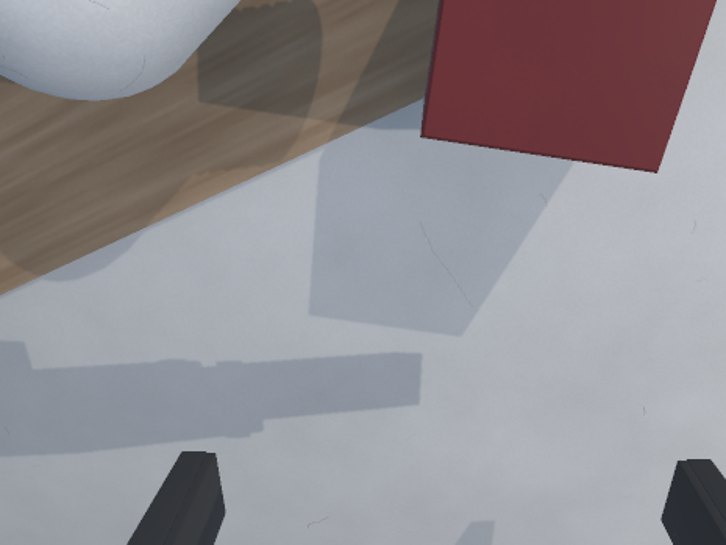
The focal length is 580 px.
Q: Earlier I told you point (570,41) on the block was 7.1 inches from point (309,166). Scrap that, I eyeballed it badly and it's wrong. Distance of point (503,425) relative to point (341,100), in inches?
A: 4.8 inches.
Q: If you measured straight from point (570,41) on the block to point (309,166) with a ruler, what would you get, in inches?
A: 3.4 inches.
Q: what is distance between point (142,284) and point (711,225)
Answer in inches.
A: 7 inches.
